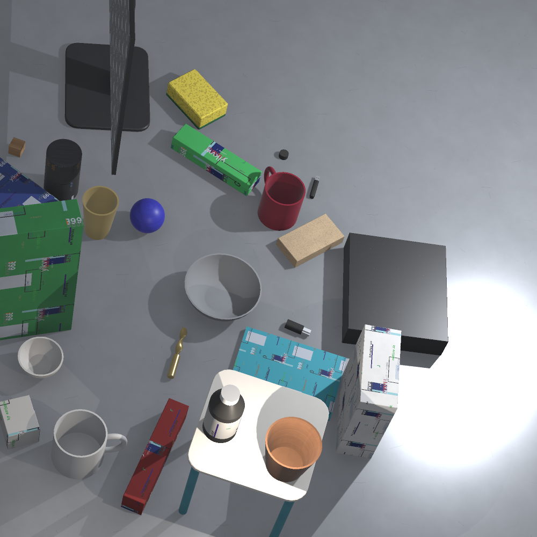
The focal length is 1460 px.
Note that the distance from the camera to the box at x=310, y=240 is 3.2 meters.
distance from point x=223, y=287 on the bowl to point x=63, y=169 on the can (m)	0.42
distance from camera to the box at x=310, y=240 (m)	3.2
